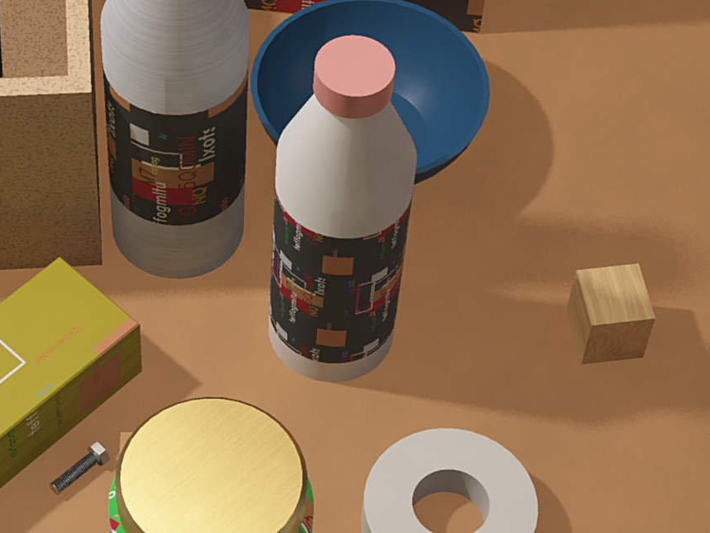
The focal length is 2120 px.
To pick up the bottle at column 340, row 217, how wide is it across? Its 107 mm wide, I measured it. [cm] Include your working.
Real span ~ 10.7 cm, as given
Answer: 10.7 cm
